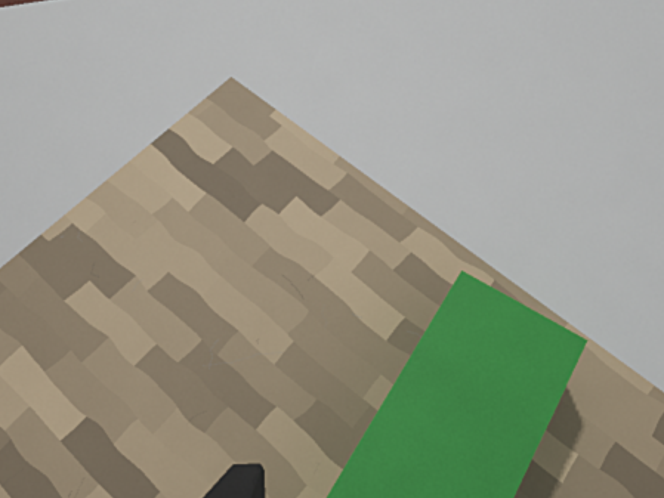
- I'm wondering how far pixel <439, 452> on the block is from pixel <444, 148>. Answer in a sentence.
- A straight line from pixel <439, 452> on the block to pixel <444, 148> would be 12.7 centimetres long.
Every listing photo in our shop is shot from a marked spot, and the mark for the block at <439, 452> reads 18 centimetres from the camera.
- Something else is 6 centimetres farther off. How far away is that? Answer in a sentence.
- It works out to 24 centimetres.
